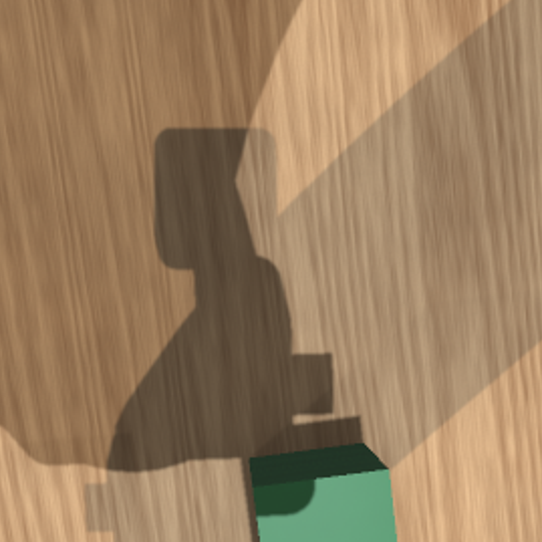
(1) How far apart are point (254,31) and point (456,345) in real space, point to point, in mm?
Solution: 144 millimetres
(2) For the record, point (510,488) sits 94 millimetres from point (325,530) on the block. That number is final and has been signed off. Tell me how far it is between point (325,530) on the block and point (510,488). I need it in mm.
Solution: 94 millimetres
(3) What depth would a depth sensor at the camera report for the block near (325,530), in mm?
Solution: 245 millimetres
